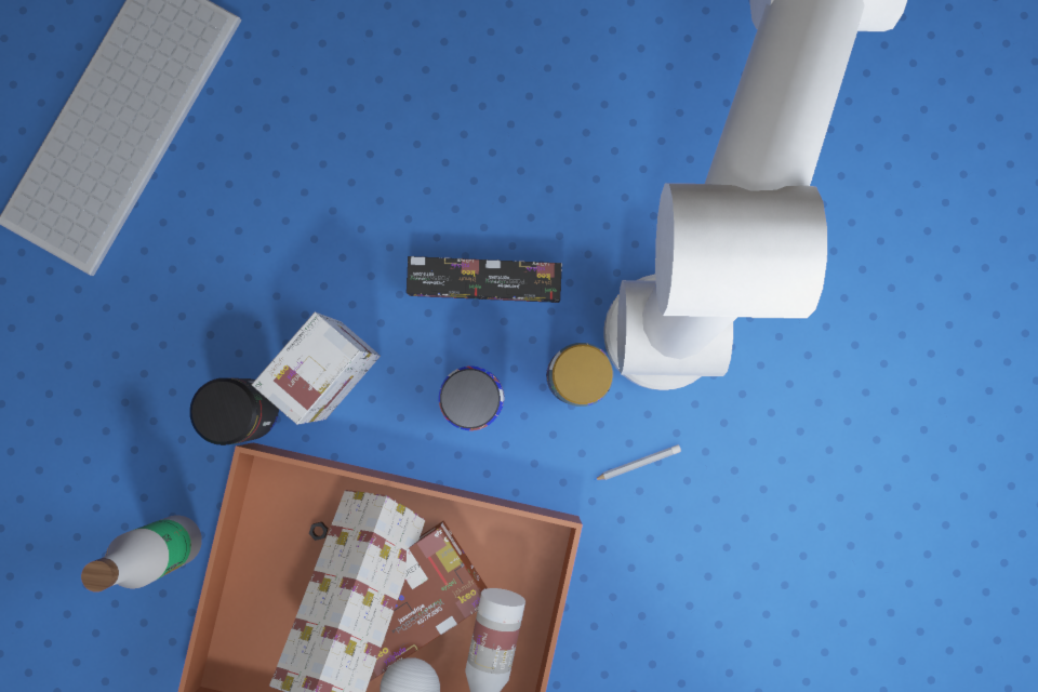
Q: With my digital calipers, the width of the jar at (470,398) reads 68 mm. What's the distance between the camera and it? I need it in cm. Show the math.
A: Actual size = 6.8 cm (as stated)
Edges: (439, 398), (503, 398)
Size in pixels = 503 - 439 = 64 px
Focal length: about 1020 px
Distance from the camera = focal length * actual size / size in pixels = 1020 * 6.8 / 64 = 108.4 cm
